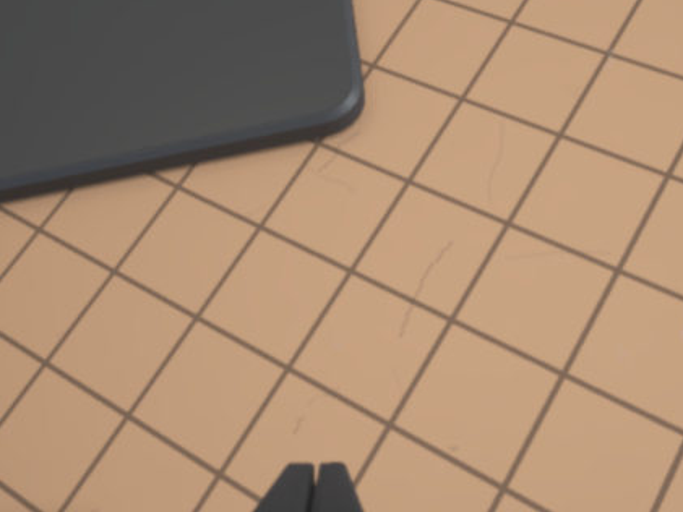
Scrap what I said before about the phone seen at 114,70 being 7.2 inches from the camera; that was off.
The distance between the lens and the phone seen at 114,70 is 8 inches.
